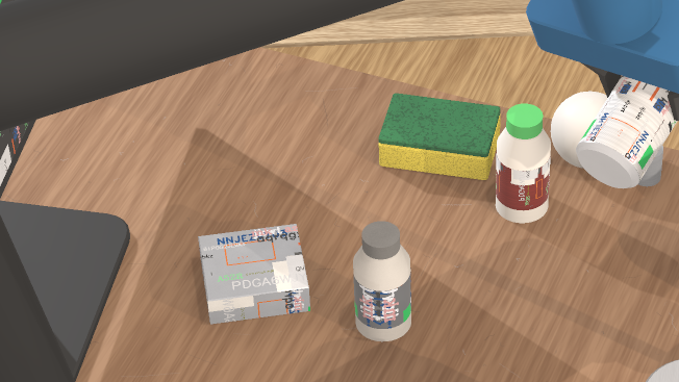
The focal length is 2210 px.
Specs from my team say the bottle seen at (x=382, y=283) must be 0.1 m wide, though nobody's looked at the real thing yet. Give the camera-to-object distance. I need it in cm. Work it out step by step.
Actual size ~ 4.5 cm
Edges: (354, 281), (410, 281)
Apparent size = 410 - 354 = 56 px
Depth = focal length * actual size / apparent size = 2210 * 4.5 / 56 = 177.6 cm
